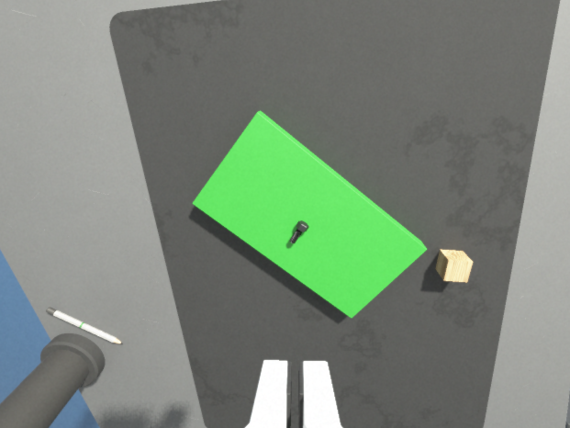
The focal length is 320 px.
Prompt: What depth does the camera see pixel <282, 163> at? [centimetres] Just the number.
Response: 35.3

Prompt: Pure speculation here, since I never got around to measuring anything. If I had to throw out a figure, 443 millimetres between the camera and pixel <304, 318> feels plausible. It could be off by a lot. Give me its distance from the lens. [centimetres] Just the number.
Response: 45.3

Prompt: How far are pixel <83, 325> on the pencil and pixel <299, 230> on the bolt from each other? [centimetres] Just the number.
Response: 36.5

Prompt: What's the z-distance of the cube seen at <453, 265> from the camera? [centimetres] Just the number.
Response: 37.6

